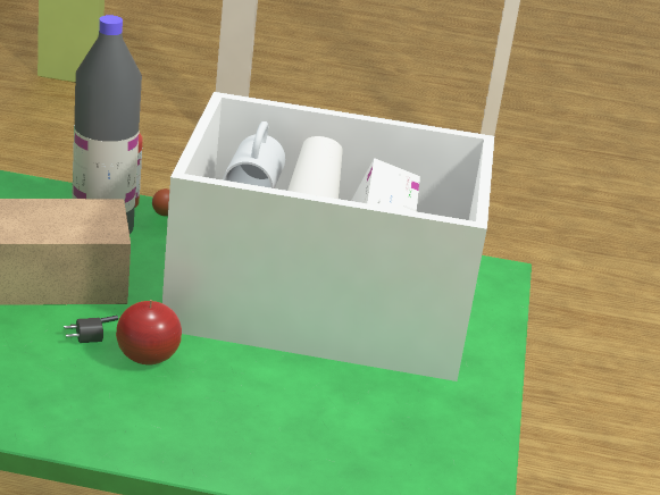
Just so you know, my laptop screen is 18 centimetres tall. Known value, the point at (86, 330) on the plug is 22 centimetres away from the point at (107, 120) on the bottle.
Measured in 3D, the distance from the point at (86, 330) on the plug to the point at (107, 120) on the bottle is 22 centimetres.
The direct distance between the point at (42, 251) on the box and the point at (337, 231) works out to 28 centimetres.
